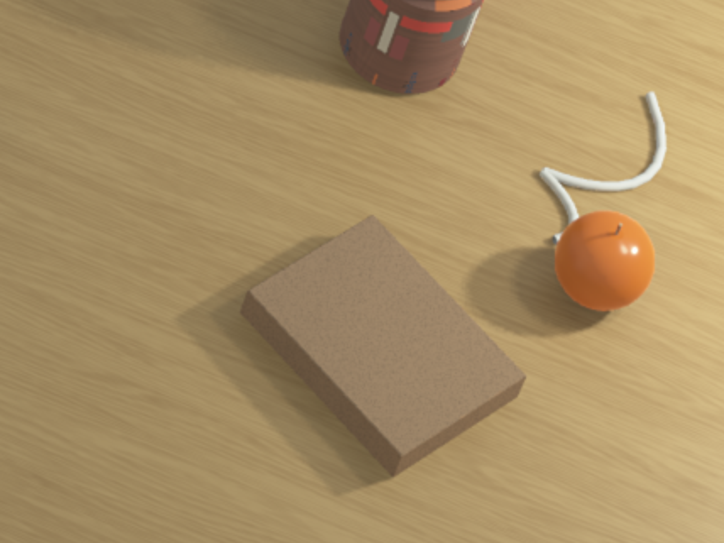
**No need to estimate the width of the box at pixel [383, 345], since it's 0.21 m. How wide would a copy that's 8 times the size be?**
It works out to 1.68 m.

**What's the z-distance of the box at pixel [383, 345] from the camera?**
4.36 m from the camera.

